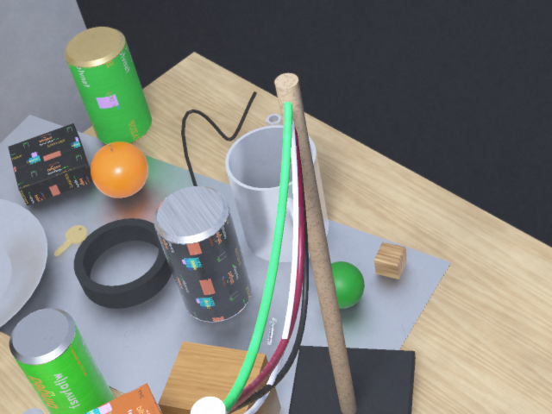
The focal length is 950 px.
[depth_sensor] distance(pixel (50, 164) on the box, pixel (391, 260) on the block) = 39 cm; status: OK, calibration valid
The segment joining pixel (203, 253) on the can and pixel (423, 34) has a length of 186 cm.
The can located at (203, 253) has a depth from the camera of 80 cm.
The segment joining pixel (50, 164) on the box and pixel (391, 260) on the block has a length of 39 cm.
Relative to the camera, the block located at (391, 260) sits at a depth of 86 cm.
